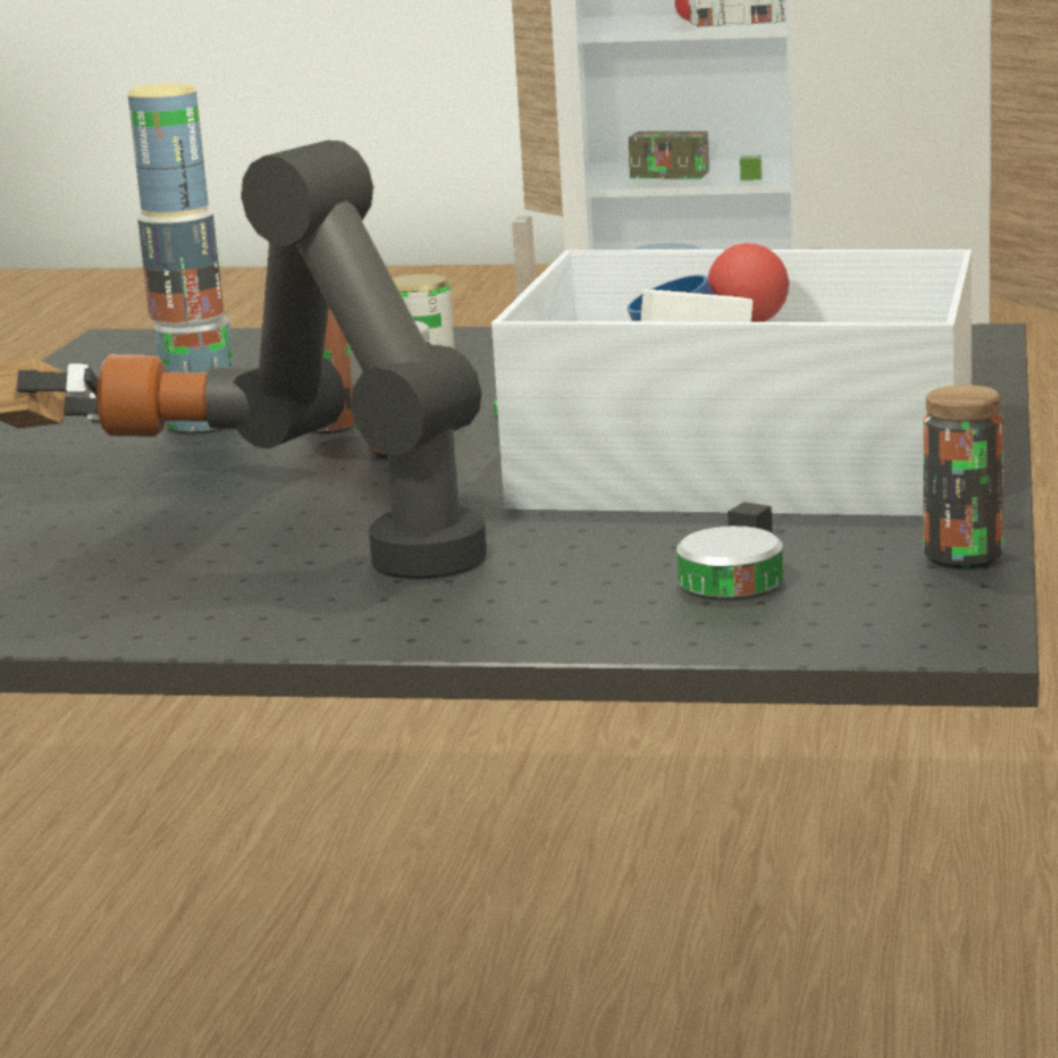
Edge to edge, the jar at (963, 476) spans 0.06 m.
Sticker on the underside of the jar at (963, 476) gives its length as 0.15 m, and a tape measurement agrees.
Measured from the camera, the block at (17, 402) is 2.13 m away.
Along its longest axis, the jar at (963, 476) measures 0.15 m.
